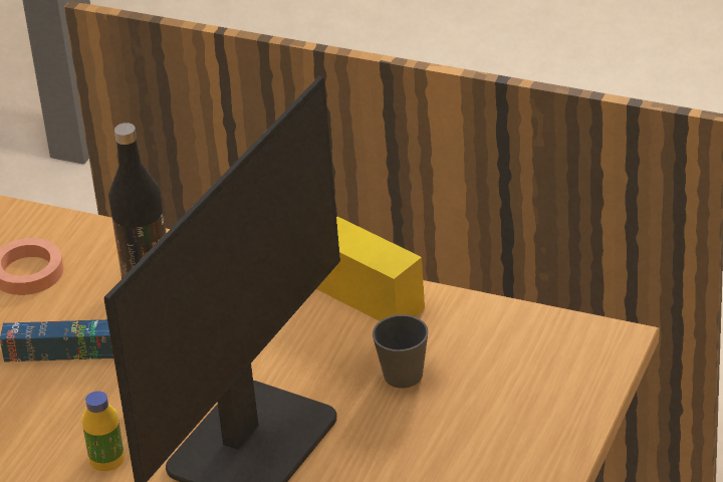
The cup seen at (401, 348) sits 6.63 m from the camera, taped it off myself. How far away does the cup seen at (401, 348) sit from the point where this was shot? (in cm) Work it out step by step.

Depth ≈ 663.0 cm (from the question)
So the depth is 663.0 cm.
